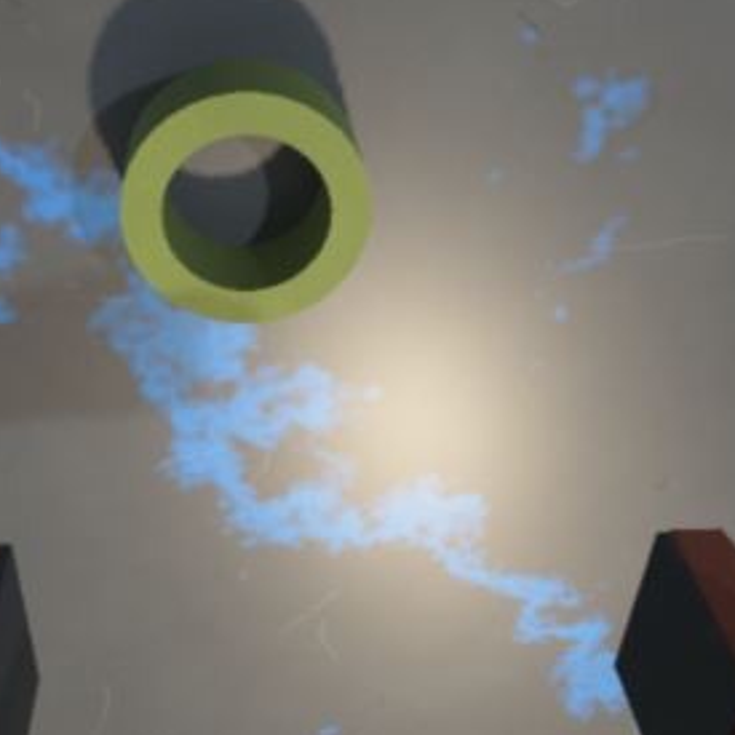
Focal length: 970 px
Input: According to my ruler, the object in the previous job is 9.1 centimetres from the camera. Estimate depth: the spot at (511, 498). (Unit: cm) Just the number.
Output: 25.8
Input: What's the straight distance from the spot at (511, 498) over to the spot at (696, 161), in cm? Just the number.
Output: 9.6
